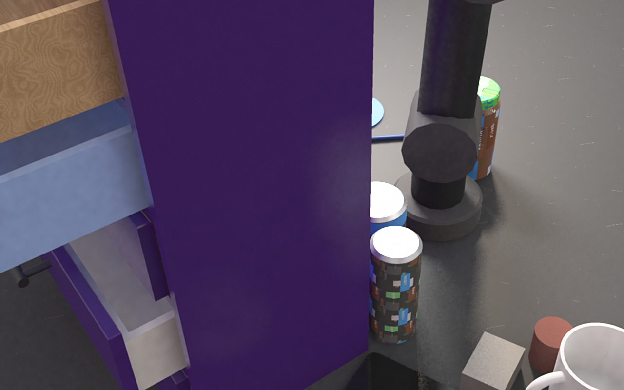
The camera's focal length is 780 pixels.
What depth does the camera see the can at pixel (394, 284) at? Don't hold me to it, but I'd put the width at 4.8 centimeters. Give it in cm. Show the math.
Real size ≈ 5.1 cm
Edges: (369, 284), (418, 286)
Size in the image = √((418 - 369)² + (286 - 284)²) = 49 px
Depth = focal length × real size / size in the image = 780 × 5.1 / 49 = 81.2 cm
